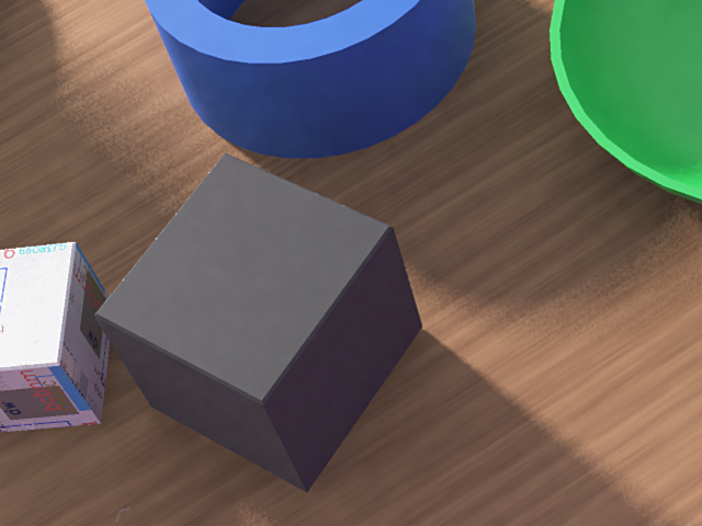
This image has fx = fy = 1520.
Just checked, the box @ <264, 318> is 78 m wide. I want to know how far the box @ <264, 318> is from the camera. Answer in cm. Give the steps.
78 m can't be right, so I'll go by the picture.
Physical span ≈ 7.8 cm
Edges: (156, 236), (377, 390)
Span in pixels = √((377 - 156)² + (390 - 236)²) = 269 px
Depth = focal length · physical span / span in pixels = 1520 · 7.8 / 269 = 44.1 cm
